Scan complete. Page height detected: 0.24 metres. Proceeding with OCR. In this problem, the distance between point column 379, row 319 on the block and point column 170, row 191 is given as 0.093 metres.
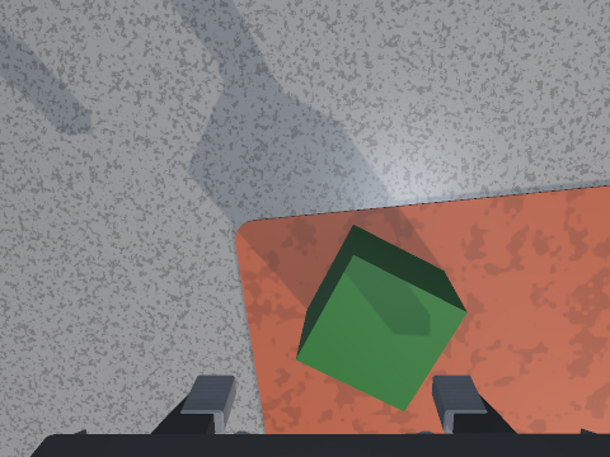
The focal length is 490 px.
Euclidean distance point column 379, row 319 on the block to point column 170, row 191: 0.093 metres
